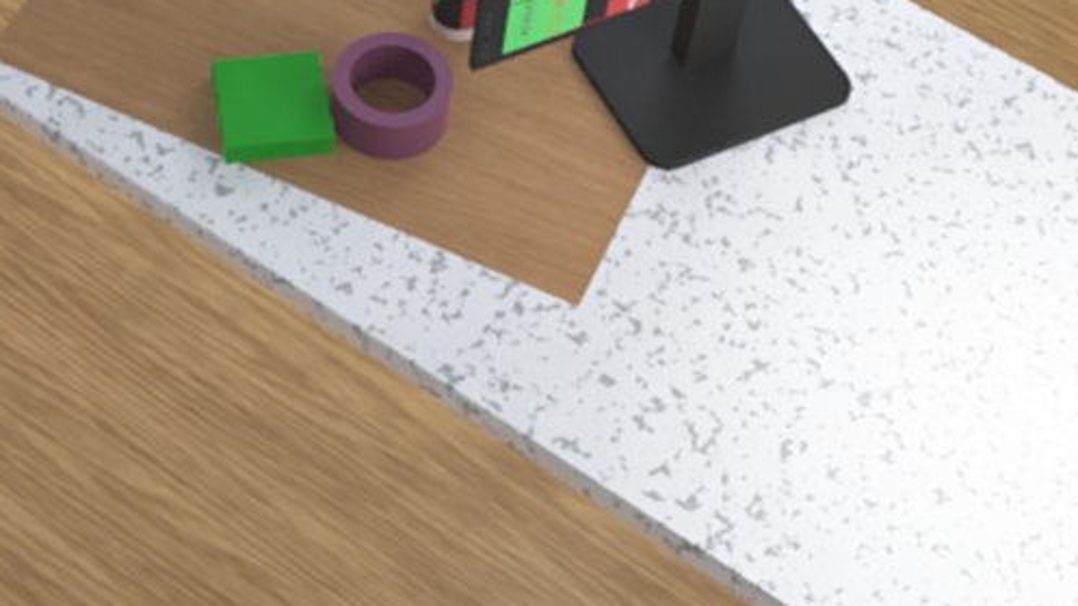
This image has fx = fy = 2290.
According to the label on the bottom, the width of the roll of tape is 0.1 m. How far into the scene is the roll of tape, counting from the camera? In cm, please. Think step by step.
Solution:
Actual span = 10.0 cm (as stated)
Edges: (332, 96), (451, 96)
Span in the image = 451 − 332 = 119 px
Distance from the camera = focal length × actual span ÷ span in the image = 2290 × 10.0 ÷ 119 = 192.4 cm
